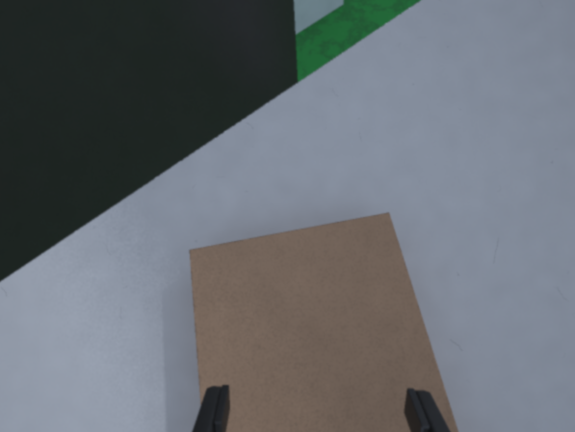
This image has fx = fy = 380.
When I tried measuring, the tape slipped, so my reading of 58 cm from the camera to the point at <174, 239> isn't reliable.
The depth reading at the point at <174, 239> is 23.5 cm.
